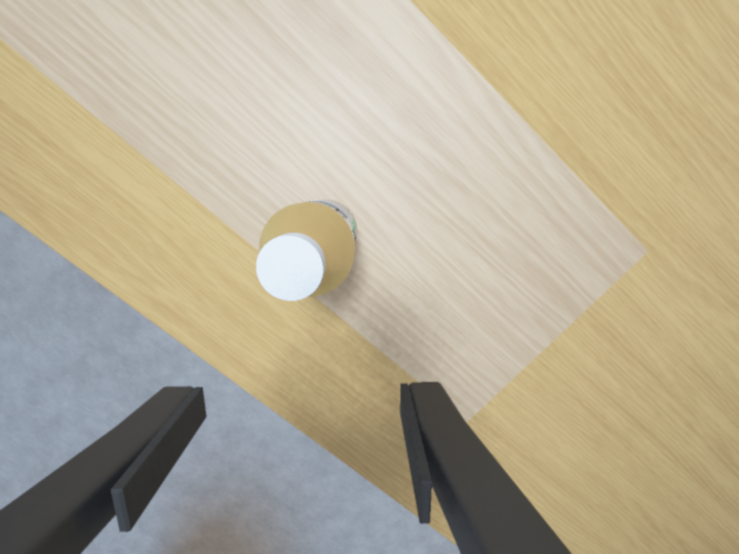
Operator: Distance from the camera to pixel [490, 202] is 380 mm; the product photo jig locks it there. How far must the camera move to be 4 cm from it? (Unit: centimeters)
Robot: 34
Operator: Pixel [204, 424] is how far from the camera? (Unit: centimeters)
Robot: 140.4
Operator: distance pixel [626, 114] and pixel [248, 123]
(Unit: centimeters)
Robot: 38
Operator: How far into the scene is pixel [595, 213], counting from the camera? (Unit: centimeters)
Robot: 38.5
